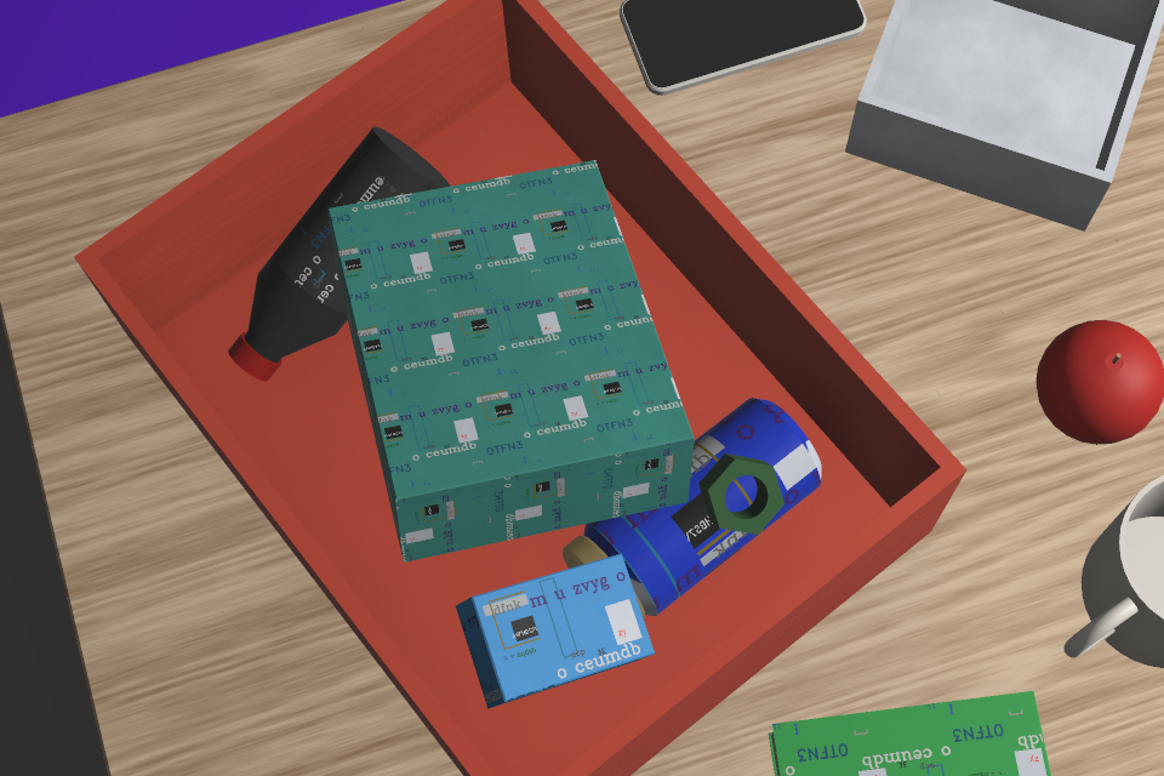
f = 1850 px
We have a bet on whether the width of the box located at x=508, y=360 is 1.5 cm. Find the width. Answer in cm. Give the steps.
Distance from the camera ≈ 94.8 cm
Opposite edges: (362, 386), (653, 324)
Apparent span = √((653 - 362)² + (386 - 324)²) = 298 px
Real span = distance from the camera × apparent span / focal length = 94.8 × 298 / 1850 = 15.3 cm
